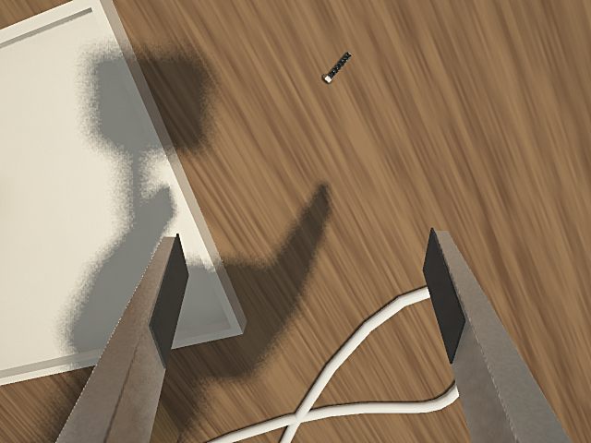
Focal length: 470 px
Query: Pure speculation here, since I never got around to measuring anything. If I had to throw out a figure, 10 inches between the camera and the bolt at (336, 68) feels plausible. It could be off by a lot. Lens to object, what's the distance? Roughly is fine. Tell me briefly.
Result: 9 inches from the camera.
